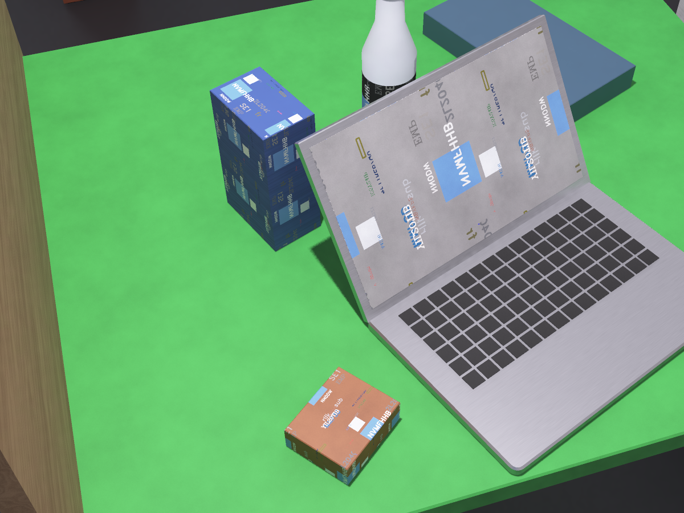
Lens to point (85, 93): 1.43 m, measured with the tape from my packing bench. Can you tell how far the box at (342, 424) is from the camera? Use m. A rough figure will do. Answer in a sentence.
The box at (342, 424) has a depth from the camera of 1.01 m.
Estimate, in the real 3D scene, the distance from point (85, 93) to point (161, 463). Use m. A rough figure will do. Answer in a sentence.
The distance from point (85, 93) to point (161, 463) is 0.64 m.
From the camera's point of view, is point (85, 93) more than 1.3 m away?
Yes.
